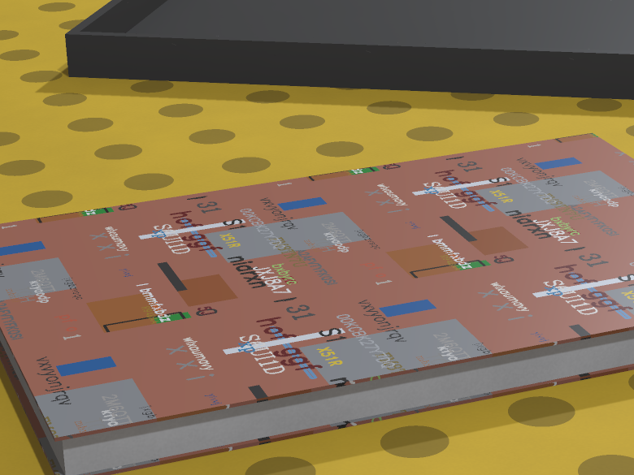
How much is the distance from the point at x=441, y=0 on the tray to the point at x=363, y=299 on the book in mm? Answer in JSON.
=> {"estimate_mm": 360}
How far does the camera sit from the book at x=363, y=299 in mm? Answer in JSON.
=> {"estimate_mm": 519}
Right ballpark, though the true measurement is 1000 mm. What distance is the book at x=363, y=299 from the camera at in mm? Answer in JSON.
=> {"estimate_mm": 1000}
